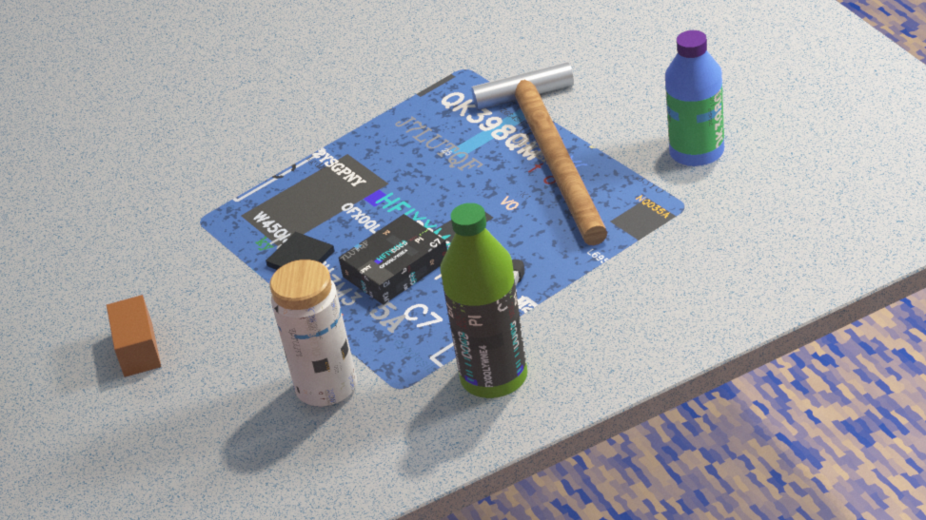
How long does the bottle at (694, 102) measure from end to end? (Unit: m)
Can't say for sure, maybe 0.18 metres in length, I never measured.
Approximately 0.15 metres.
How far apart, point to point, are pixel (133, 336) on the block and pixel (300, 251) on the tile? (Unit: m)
Approximately 0.21 metres.
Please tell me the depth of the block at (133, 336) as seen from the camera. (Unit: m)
Approximately 1.78 metres.
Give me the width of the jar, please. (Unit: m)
Approximately 0.06 metres.
